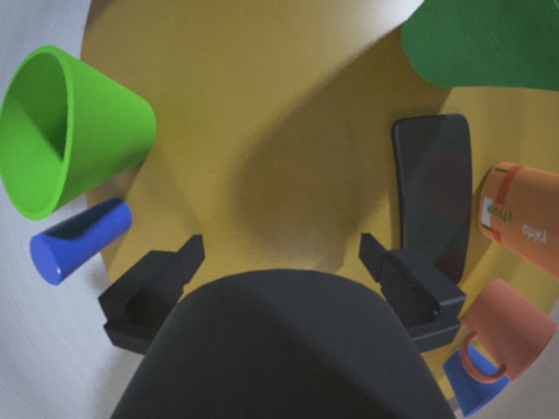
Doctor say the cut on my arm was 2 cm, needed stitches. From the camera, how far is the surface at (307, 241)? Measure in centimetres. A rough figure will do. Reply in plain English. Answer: Along the camera's viewing axis, the surface at (307, 241) is 14 cm out.
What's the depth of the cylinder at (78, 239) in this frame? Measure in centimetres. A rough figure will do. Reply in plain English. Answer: The camera sees the cylinder at (78, 239) at a depth of 8 cm.
